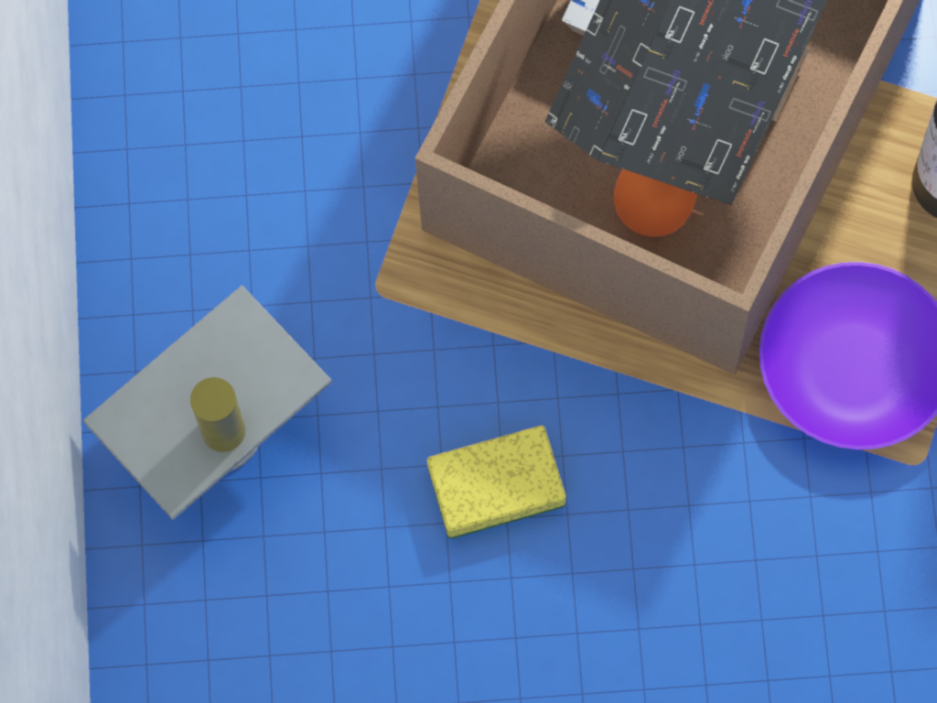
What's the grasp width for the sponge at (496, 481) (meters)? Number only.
0.07
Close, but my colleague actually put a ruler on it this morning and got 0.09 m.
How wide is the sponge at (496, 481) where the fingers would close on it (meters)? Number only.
0.09
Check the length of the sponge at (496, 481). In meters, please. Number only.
0.13
